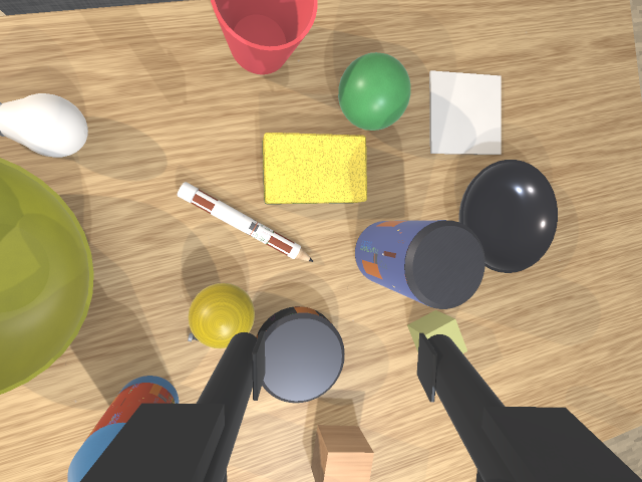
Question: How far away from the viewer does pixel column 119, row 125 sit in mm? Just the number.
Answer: 316

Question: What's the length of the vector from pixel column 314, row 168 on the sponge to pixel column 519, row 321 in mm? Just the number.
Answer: 304

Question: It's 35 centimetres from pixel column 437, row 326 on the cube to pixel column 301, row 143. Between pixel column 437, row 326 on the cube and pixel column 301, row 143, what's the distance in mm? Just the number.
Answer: 350

